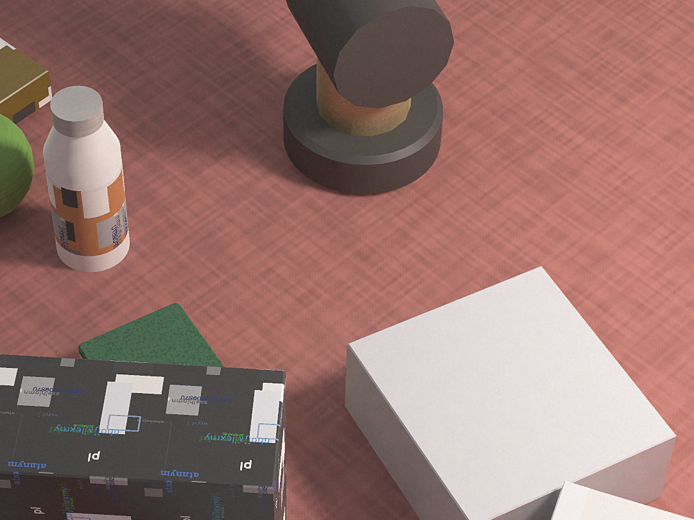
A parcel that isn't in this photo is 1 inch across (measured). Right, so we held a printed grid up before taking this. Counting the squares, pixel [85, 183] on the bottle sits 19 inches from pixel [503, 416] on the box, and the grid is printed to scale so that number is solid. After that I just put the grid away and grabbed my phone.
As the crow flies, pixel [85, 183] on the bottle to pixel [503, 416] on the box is 19 inches.
